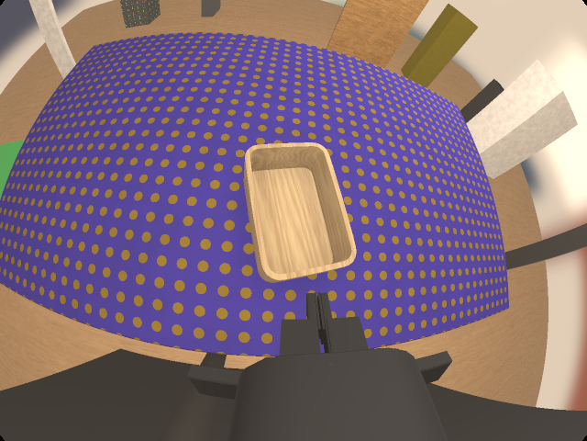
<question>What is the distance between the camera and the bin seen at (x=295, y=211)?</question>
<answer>Approx. 34.1 cm</answer>
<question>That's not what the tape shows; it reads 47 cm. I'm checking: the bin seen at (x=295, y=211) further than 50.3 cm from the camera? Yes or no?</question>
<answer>No</answer>
